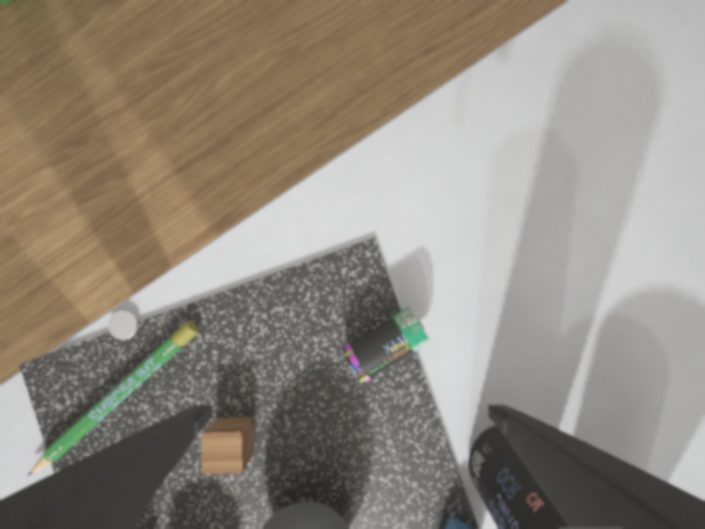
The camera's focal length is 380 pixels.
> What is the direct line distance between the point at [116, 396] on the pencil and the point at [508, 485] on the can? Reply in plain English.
approx 24.2 cm
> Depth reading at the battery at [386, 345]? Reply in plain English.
Its depth is about 23 cm.
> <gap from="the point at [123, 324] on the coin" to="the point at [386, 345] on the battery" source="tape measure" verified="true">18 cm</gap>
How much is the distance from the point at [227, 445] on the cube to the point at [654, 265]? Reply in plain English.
I get 30.3 cm.
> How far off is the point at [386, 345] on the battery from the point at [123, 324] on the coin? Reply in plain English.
Using the given value, 18 cm.
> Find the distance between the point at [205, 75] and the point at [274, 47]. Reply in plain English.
20 cm
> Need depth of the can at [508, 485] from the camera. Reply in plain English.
The camera is 19.8 cm from the can at [508, 485].
